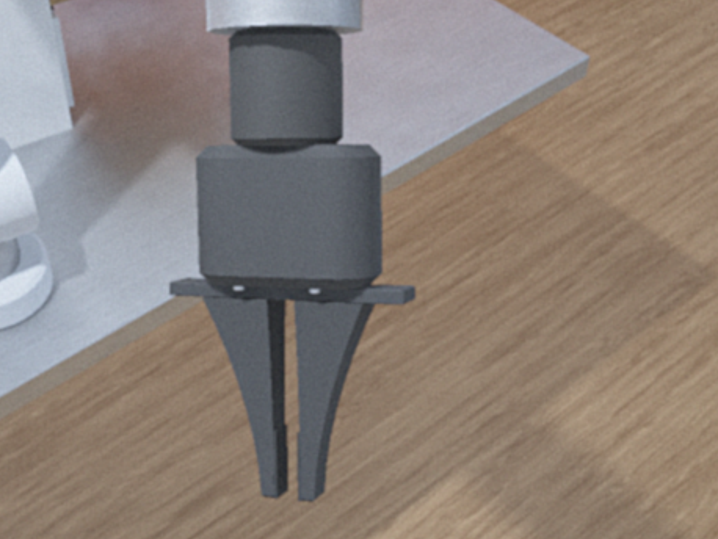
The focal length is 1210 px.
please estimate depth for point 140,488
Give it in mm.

1864 mm.

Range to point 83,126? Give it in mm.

It's about 1245 mm away.

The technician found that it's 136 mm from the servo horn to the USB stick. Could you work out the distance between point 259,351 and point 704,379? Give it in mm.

approx 1676 mm

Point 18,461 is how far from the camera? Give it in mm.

The depth is 1893 mm.

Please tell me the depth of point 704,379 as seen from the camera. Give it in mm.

2054 mm or so.

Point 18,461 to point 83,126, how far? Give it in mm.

They're about 830 mm apart.

